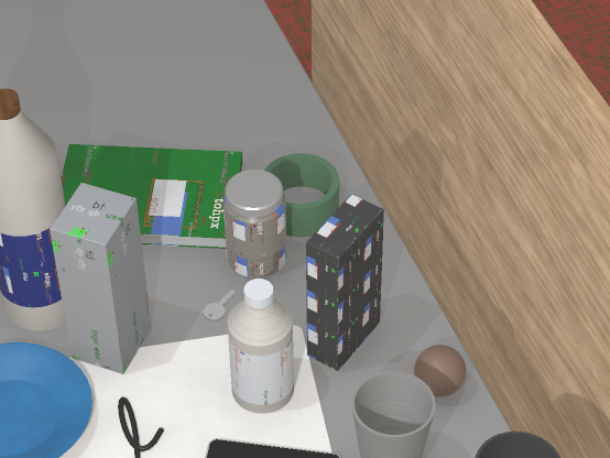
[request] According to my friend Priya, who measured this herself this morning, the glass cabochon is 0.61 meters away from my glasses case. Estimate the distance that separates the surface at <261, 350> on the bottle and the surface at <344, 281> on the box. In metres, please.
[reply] 0.11 meters.
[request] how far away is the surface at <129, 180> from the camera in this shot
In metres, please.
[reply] 2.09 meters.
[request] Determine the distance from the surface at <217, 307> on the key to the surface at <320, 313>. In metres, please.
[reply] 0.17 meters.
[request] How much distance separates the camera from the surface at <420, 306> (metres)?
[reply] 1.97 meters.
